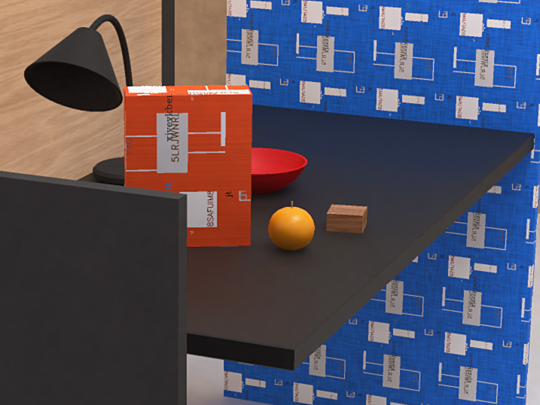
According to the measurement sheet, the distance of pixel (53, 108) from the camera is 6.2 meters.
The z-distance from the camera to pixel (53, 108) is 6.2 meters.
